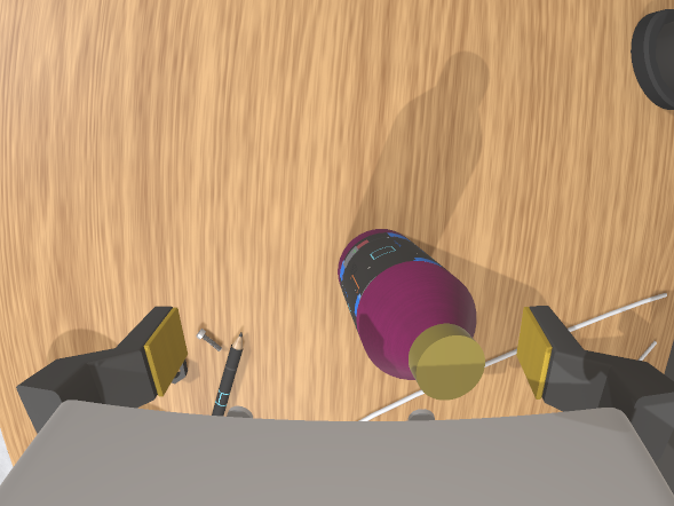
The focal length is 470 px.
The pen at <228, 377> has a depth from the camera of 33 cm.
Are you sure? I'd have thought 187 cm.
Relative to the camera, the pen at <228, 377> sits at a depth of 33 cm.
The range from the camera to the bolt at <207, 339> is 33 cm.
